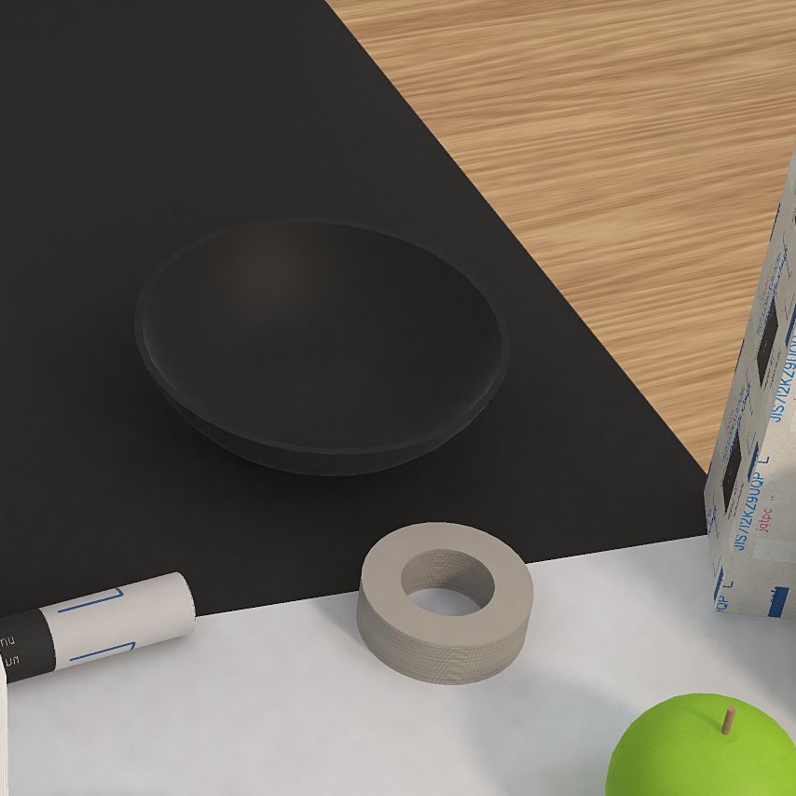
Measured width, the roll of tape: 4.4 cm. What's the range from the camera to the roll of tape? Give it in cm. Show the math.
True size = 4.4 cm (as stated)
Opposite edges: (360, 586), (528, 620)
Size in pixels = √((528 − 360)² + (620 − 586)²) = 171 px
Focal length ≈ 2240 px
Depth = focal length × true size / size in pixels = 2240 × 4.4 / 171 = 57.6 cm
